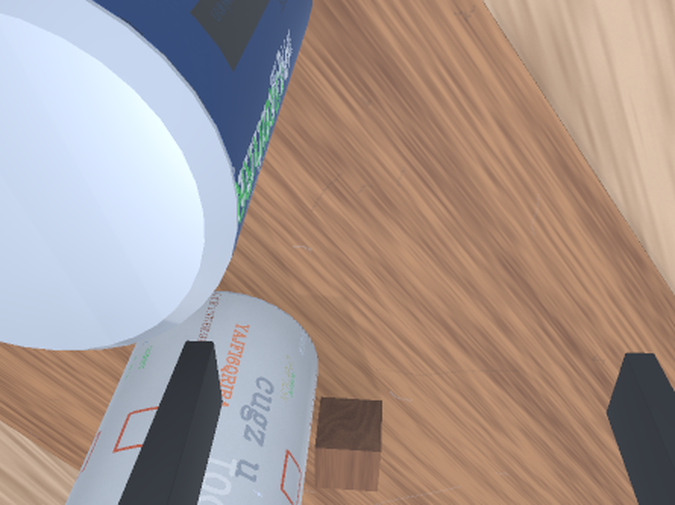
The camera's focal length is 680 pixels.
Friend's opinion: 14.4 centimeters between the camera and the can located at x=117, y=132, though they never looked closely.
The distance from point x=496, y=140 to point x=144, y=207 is 15 centimeters.
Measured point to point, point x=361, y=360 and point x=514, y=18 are 14.9 centimeters apart.
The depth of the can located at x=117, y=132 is 9.1 centimeters.
